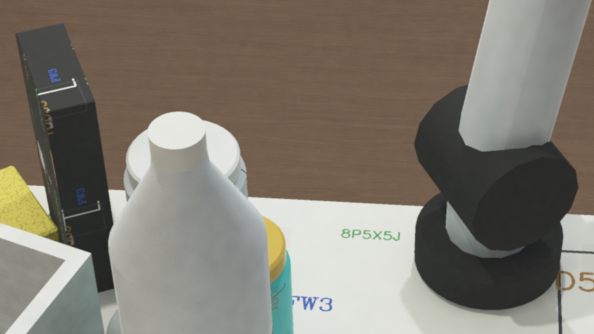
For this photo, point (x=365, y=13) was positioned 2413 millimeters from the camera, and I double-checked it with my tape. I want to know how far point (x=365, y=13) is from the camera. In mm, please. 2413 millimeters
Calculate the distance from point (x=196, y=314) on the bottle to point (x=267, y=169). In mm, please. 1329 millimeters
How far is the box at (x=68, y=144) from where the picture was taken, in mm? 1027 millimeters
